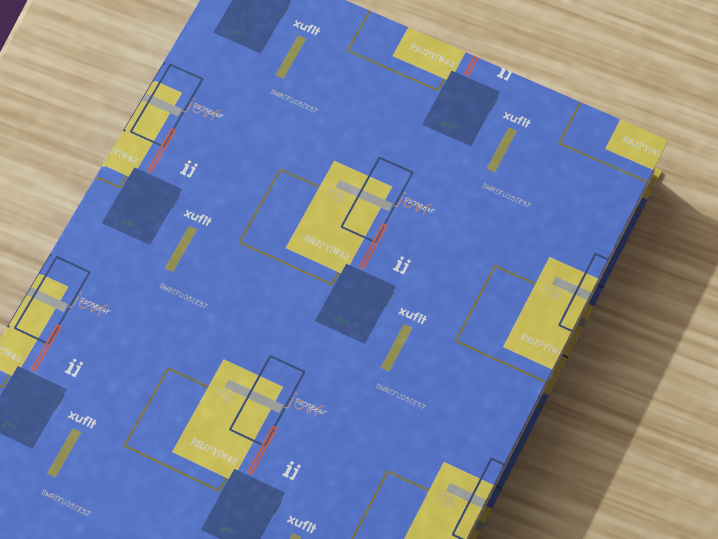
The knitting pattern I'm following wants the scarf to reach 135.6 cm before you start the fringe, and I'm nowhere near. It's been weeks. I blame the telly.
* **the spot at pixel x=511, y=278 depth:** 68.9 cm
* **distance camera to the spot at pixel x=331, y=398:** 67.7 cm
